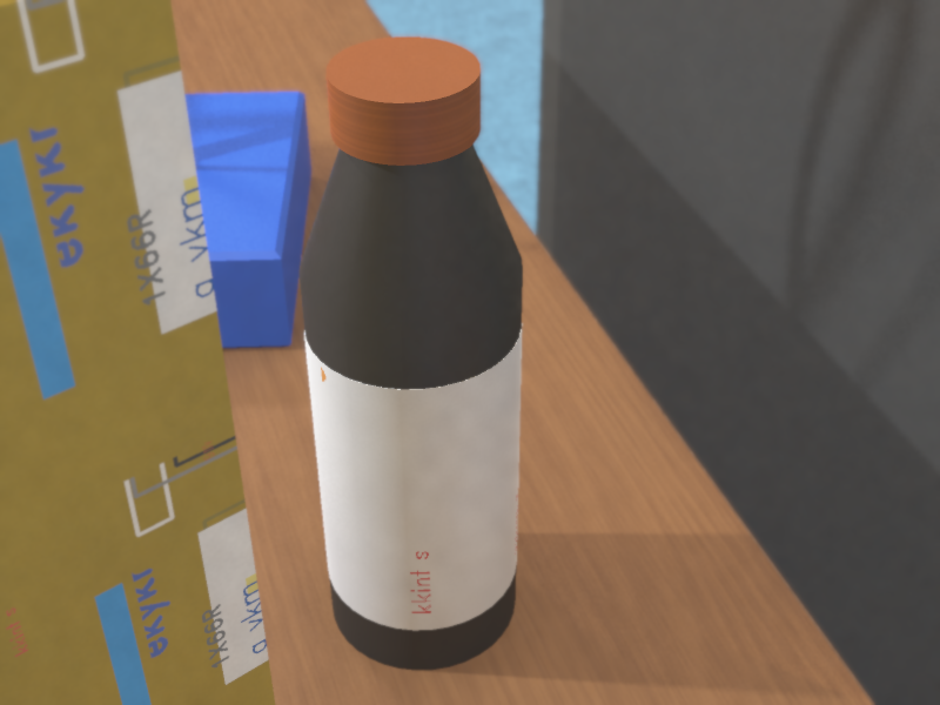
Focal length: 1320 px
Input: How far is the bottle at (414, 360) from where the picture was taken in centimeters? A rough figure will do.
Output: Close to 27 cm.
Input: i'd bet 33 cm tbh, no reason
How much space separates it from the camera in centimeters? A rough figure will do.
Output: Somewhere near 27 cm.
